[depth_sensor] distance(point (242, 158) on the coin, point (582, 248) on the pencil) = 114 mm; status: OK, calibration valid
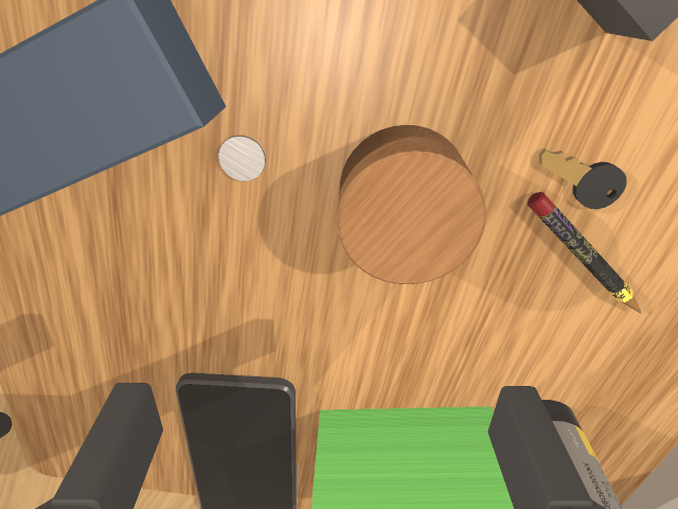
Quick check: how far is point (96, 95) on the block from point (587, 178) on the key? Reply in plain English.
I get 139 mm.
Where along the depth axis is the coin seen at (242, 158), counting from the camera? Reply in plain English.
138 mm from the camera.
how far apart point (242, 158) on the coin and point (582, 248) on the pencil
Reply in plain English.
It comes to 114 mm.
